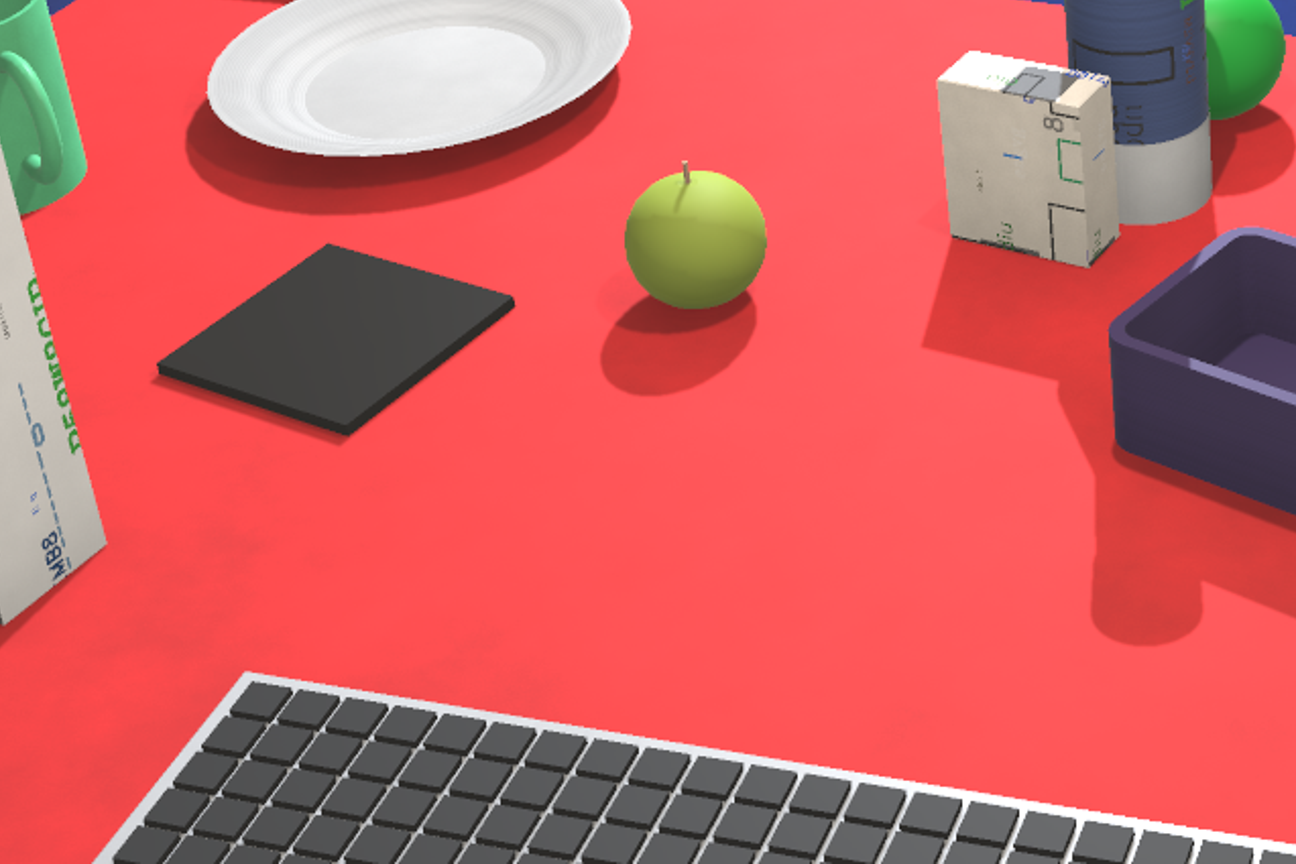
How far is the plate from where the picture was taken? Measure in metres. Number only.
1.49
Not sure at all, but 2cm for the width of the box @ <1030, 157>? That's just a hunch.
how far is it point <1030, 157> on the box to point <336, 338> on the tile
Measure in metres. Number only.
0.31
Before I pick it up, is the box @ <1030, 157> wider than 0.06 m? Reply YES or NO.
YES
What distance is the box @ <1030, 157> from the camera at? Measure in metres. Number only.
1.24
